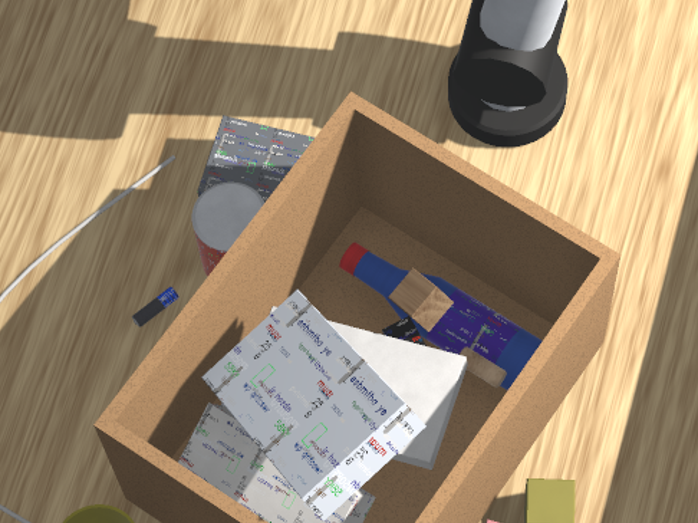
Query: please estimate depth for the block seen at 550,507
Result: Roughly 2.1 m
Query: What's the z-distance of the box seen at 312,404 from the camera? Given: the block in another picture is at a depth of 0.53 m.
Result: Roughly 1.96 m
